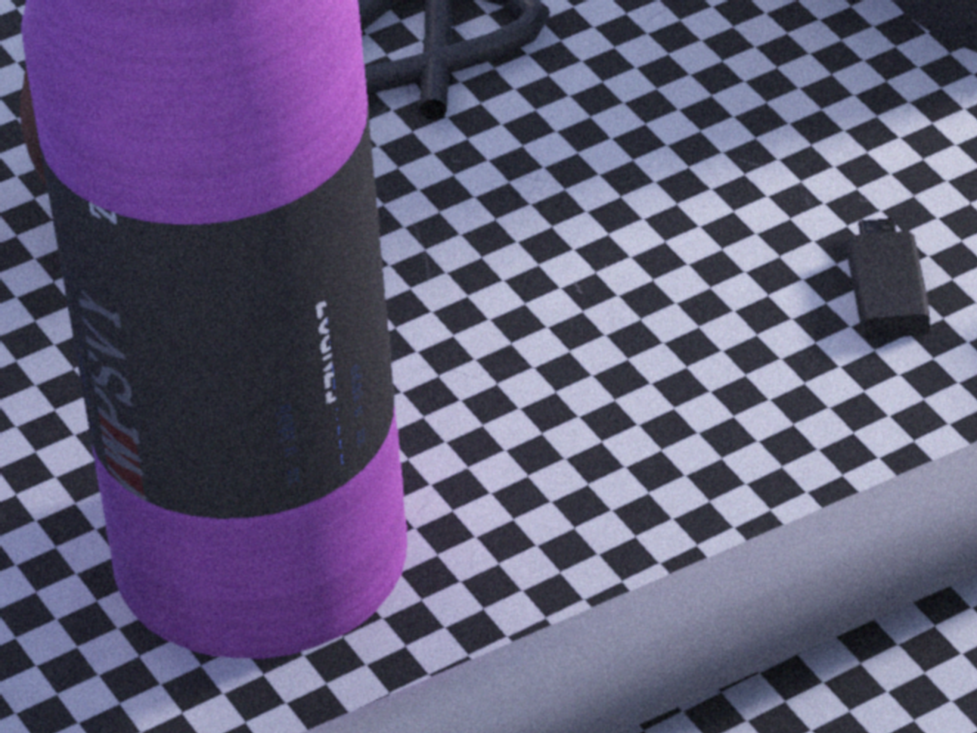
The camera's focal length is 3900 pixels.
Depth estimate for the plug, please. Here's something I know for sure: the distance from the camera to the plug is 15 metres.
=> 15 metres can't be right. It looks like about 0.844 metres.
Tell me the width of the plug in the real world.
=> 0.015 metres
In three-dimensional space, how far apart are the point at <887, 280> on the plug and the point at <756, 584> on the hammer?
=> 0.112 metres
